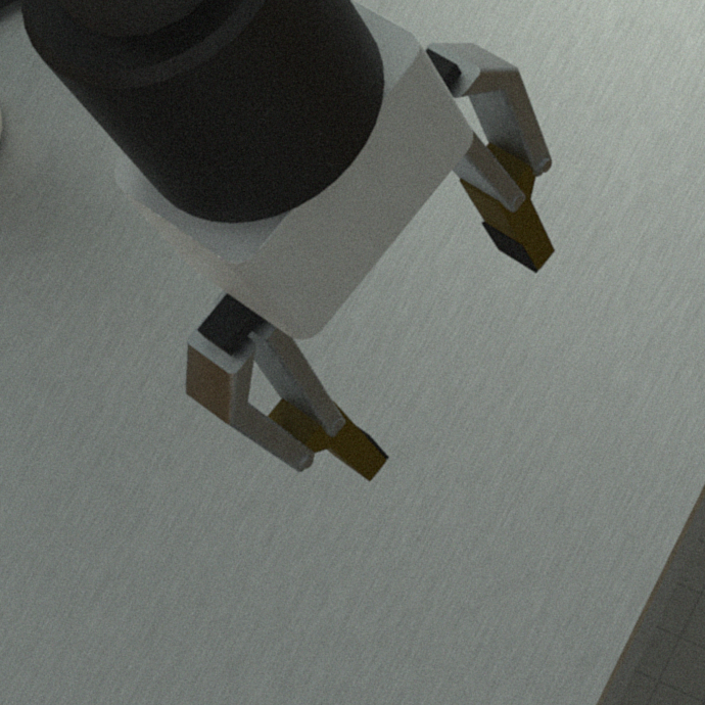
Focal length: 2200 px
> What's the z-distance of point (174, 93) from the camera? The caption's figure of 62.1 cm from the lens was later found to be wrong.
53 cm
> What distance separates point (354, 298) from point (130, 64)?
64.4 cm
